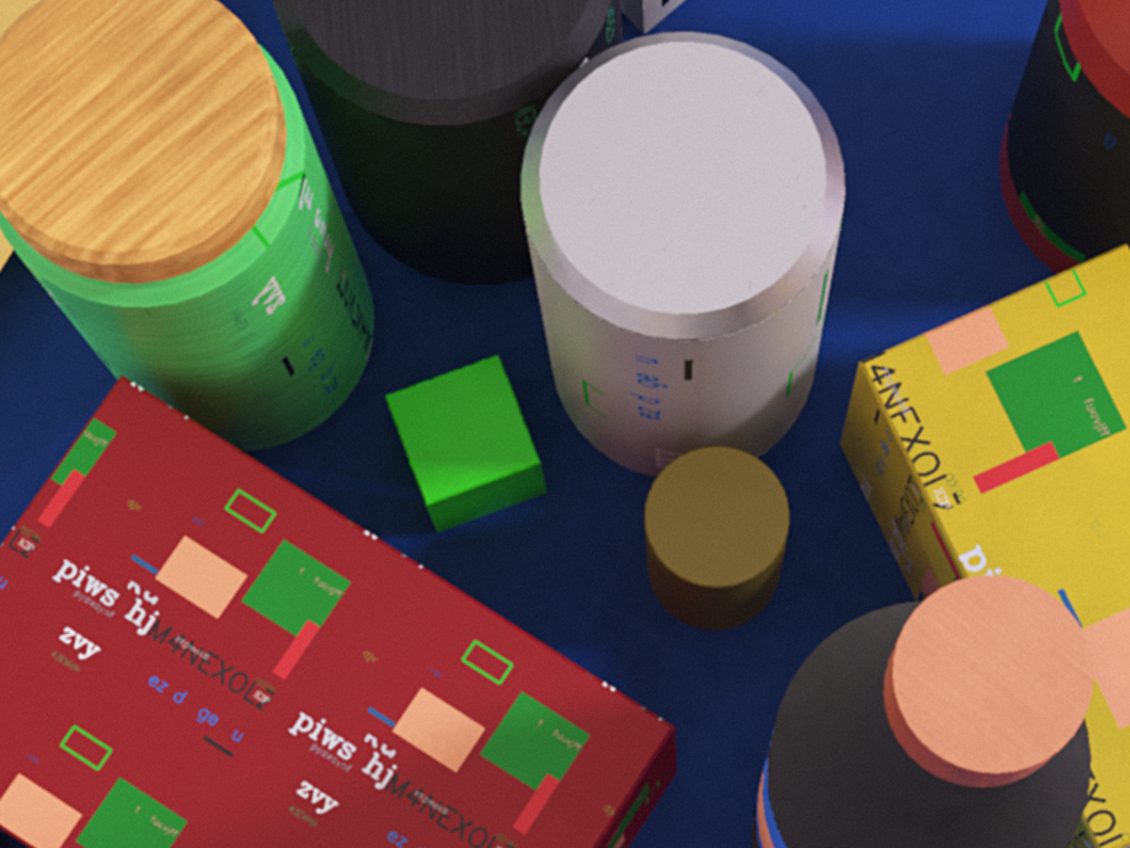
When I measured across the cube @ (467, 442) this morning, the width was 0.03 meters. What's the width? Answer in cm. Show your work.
Physical size ≈ 3.0 cm (your figure)
Answer: 3.0 cm
